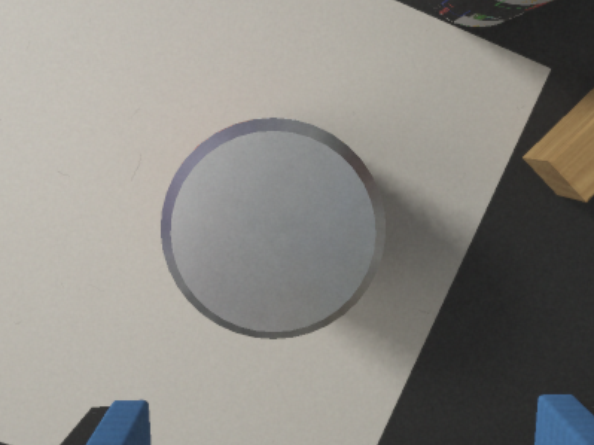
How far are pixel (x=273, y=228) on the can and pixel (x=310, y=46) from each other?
Approx. 131 mm.
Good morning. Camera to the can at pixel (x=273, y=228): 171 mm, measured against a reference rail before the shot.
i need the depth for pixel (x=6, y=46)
Approx. 256 mm.
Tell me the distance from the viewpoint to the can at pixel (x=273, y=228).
171 mm.
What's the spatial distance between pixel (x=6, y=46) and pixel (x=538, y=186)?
Approx. 248 mm.
